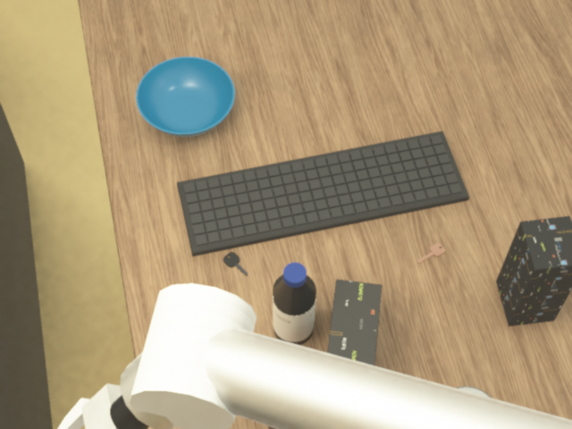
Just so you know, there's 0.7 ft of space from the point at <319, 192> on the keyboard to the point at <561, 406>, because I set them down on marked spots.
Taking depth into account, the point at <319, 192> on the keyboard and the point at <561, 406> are 0.7 ft apart.
